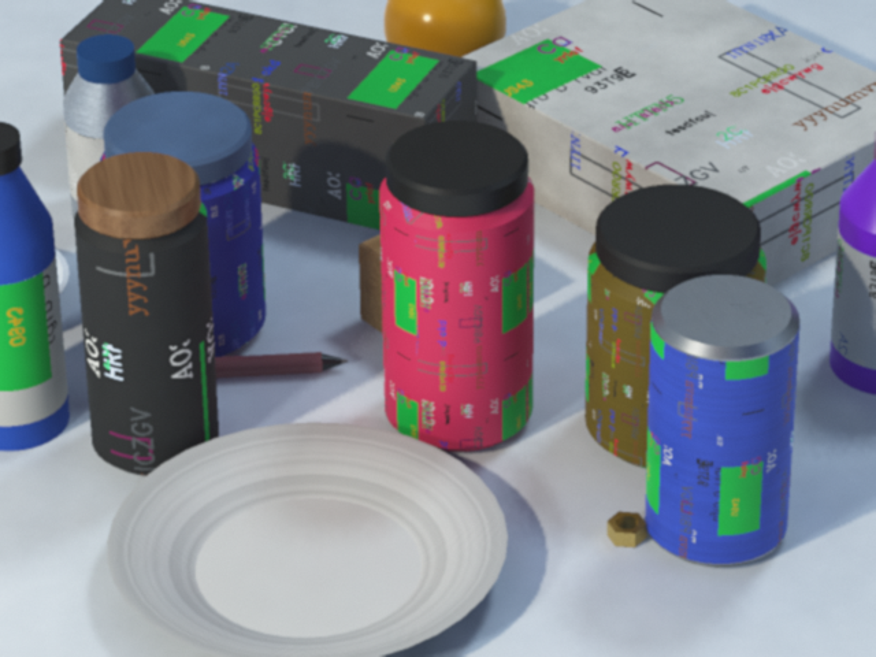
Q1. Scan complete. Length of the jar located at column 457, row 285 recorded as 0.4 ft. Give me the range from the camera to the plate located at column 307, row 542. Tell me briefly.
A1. It's 3.9 ft away.

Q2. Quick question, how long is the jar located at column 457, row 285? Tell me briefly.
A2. You said it's 0.4 ft.

